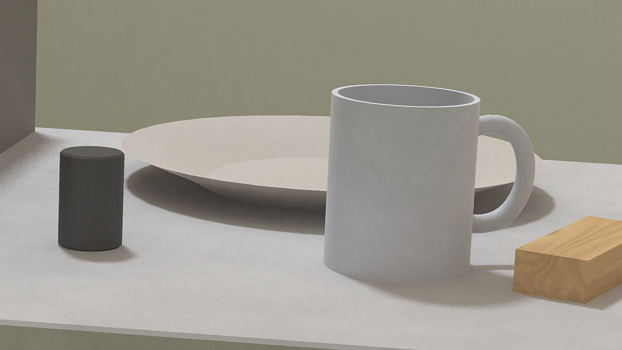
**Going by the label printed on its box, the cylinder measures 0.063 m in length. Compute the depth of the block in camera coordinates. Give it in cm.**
105.8 centimeters.

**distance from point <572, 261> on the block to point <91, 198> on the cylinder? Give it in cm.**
28.1 centimeters.

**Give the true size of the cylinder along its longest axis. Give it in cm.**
6.3 centimeters.

